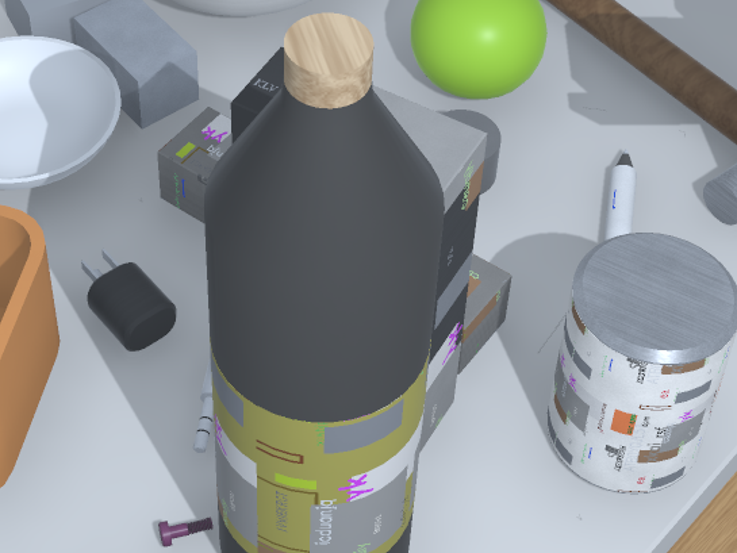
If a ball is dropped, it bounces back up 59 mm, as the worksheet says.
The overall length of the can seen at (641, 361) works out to 125 mm.
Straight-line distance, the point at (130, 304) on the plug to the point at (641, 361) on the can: 260 mm.
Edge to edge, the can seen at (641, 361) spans 72 mm.
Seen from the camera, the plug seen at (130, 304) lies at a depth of 855 mm.
